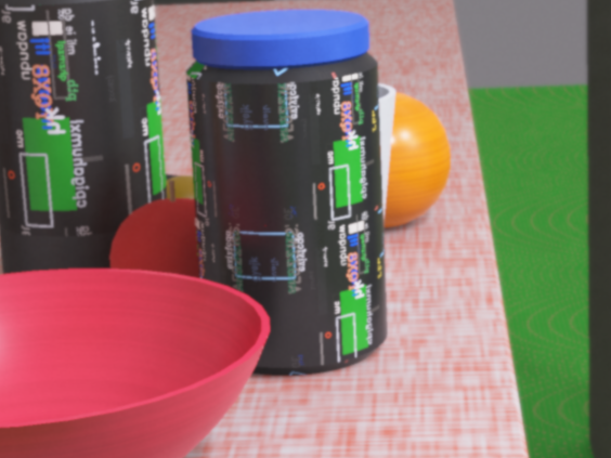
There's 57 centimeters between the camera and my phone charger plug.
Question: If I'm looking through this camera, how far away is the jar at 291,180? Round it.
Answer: About 72 centimeters.

